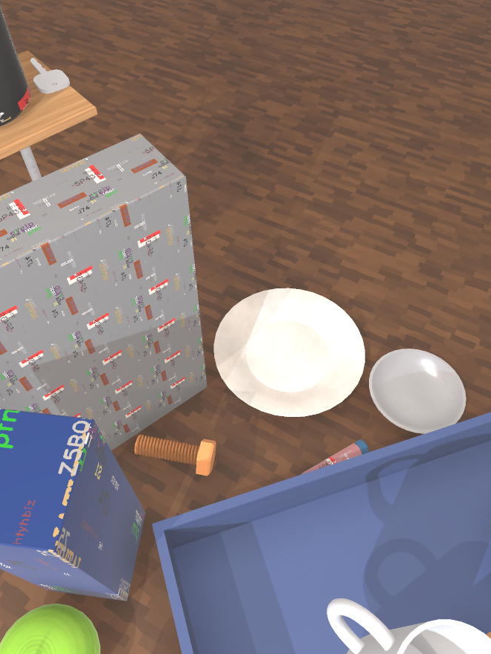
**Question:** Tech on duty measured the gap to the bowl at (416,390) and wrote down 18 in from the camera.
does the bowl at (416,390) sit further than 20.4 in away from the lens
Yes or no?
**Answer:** no

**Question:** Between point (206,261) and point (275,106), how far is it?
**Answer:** 11.1 in

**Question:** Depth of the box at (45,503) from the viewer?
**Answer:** 9 in

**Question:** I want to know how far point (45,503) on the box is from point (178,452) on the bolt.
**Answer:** 7.2 in

